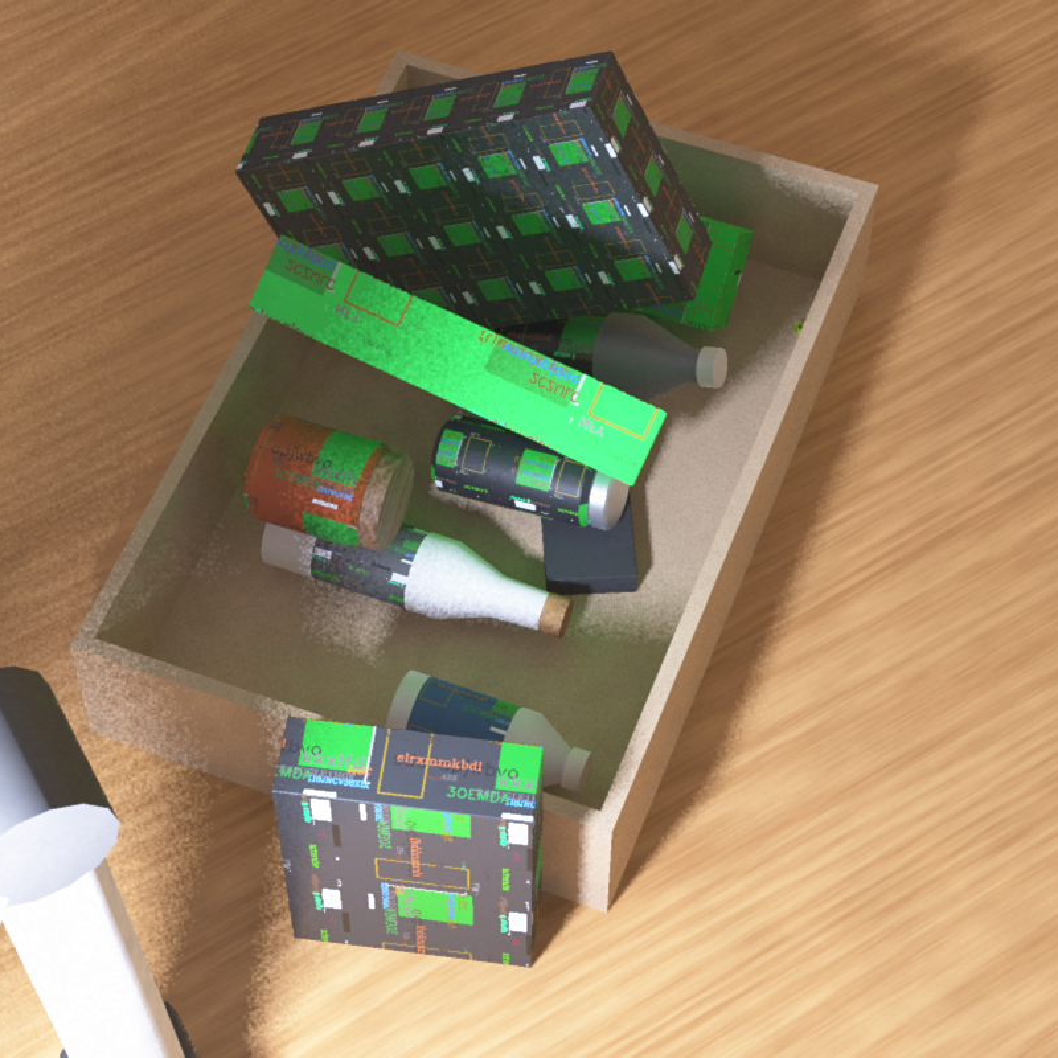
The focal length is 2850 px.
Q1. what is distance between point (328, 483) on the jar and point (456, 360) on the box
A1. 0.17 m.

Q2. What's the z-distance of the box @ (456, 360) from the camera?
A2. 1.9 m.

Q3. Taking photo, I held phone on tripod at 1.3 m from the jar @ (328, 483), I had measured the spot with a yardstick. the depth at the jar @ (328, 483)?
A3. 1.3 m.

